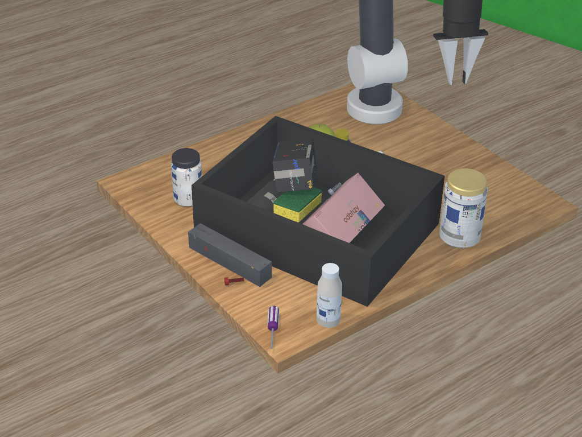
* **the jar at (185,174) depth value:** 2.18 m
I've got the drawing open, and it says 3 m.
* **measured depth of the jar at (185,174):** 3 m
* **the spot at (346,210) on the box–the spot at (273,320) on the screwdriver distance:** 0.42 m
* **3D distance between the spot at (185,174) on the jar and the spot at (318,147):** 0.4 m
